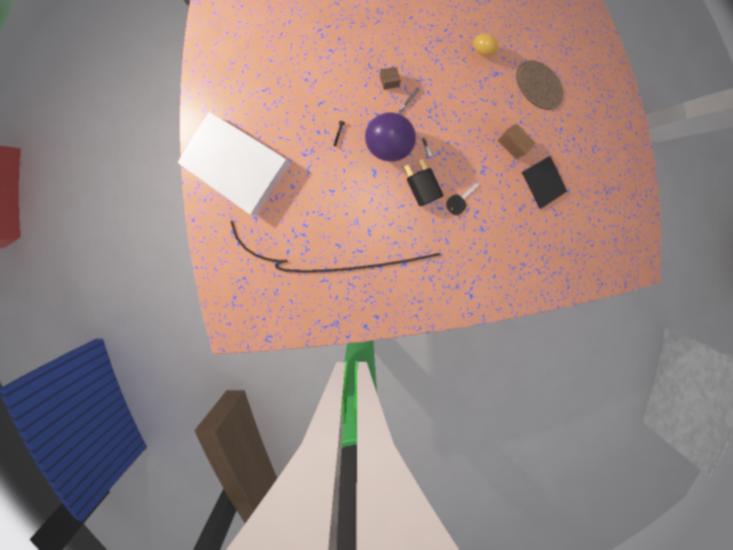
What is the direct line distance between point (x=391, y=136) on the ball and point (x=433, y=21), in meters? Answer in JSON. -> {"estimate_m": 0.261}
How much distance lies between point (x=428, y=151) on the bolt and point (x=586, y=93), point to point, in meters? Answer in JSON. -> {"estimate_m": 0.351}
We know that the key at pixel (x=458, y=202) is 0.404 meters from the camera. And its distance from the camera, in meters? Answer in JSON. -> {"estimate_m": 0.404}
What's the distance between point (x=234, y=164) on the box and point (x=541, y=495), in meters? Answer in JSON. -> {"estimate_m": 2.495}
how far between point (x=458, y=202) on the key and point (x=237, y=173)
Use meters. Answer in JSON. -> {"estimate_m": 0.312}
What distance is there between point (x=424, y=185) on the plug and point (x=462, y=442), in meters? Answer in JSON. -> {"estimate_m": 1.477}
